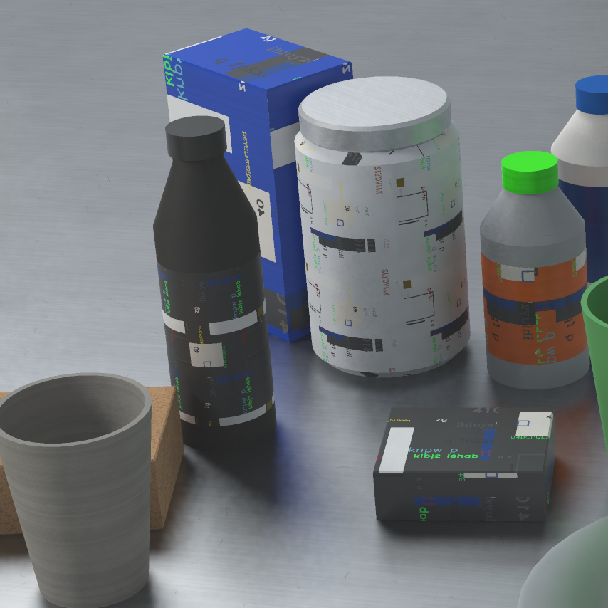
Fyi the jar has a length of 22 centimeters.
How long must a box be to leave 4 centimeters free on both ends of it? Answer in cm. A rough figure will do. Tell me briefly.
Going by the figure you gave, it's 30 centimeters.
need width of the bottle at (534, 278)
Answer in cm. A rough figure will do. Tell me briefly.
7 centimeters
